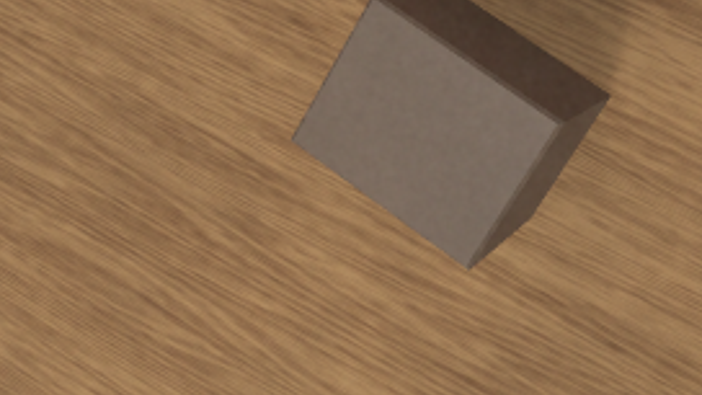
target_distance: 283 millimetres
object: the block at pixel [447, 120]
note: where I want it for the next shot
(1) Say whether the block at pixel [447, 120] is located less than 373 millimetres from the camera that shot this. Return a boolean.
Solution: True
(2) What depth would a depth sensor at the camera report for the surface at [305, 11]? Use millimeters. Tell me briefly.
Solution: It's about 392 millimetres away.
